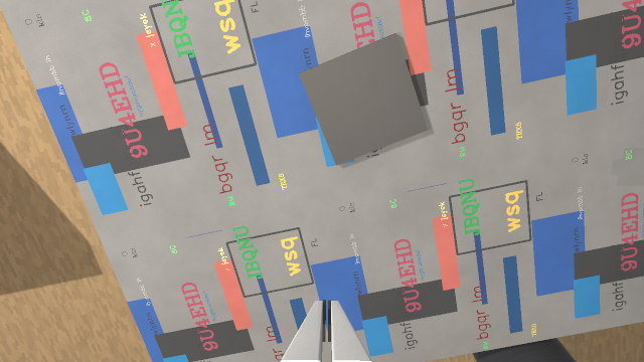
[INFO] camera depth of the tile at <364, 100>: 326 mm.
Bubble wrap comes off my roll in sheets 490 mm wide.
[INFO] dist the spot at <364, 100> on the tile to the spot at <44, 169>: 1330 mm.
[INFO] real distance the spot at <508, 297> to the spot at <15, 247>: 1563 mm.
